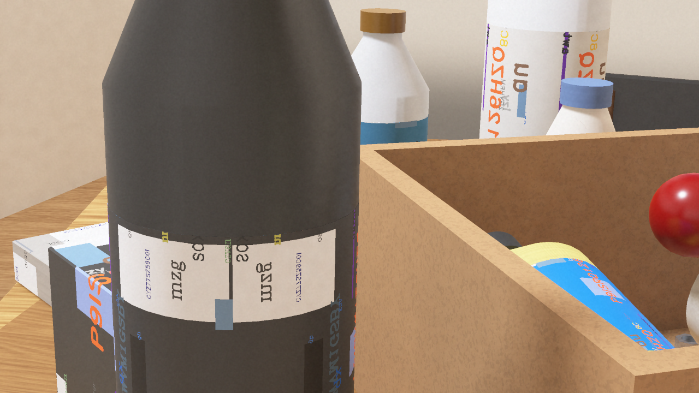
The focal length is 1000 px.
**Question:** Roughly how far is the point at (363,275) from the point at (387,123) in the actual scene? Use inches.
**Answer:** 7.3 inches

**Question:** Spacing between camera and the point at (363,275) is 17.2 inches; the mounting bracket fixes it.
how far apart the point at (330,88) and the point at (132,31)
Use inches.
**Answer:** 2 inches

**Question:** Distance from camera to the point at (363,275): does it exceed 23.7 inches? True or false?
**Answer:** false

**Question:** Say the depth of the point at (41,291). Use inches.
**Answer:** 21.7 inches

